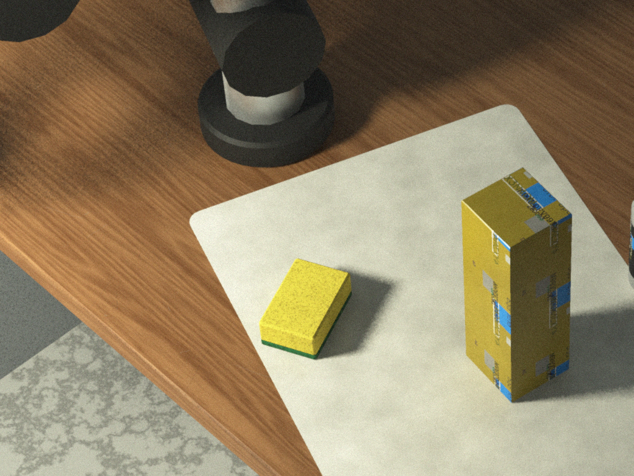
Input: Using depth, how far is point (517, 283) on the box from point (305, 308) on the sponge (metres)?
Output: 0.25 m.
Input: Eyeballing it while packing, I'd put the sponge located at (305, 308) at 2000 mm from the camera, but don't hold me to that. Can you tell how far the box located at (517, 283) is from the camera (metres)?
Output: 1.99 m.
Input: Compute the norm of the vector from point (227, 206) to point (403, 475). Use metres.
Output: 0.37 m.
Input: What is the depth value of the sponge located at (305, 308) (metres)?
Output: 2.16 m.
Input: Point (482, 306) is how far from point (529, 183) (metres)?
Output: 0.13 m.
